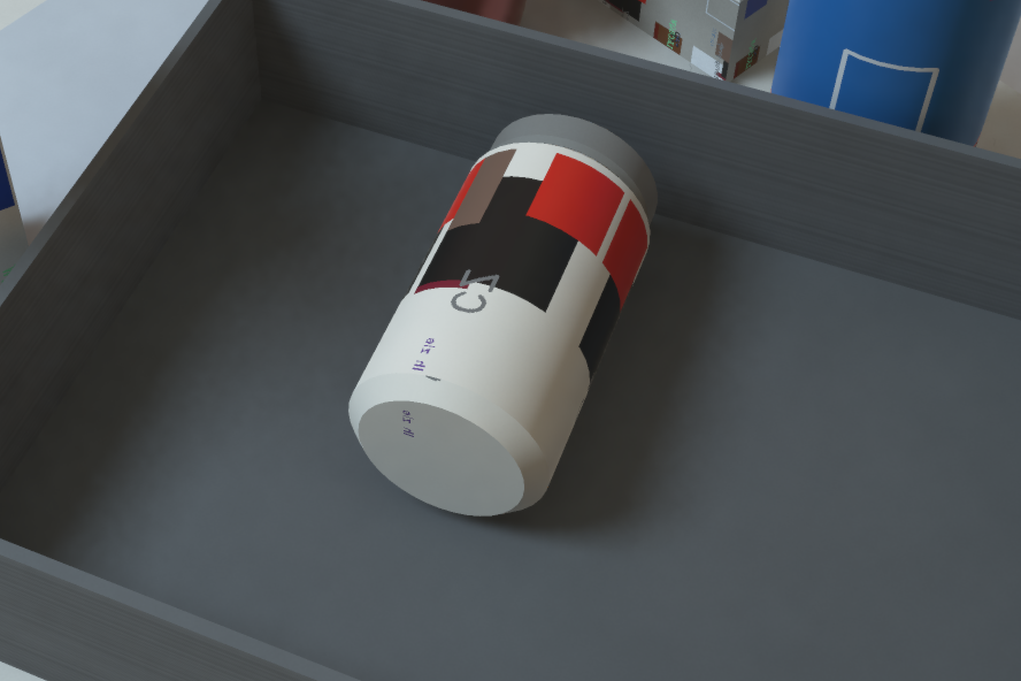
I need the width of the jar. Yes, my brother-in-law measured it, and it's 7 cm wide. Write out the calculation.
Physical size = 7.0 cm (your figure)
So the width is 7.0 cm.
